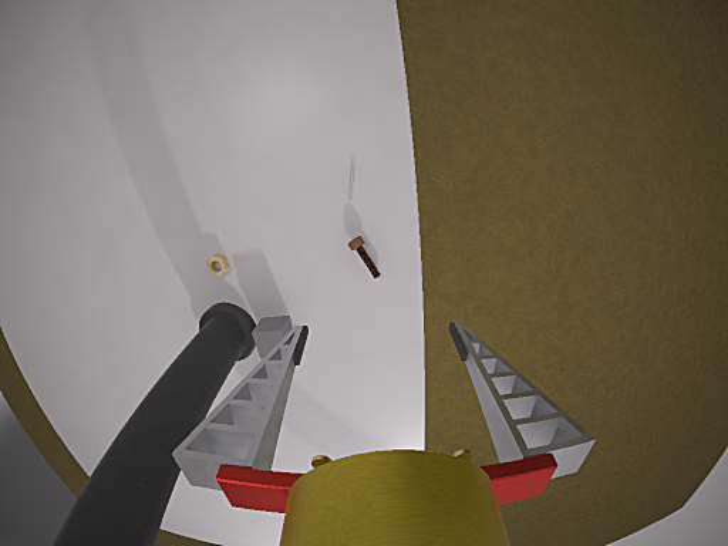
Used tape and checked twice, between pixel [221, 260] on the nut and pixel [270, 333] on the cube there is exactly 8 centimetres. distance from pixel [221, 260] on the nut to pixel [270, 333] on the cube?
8 centimetres
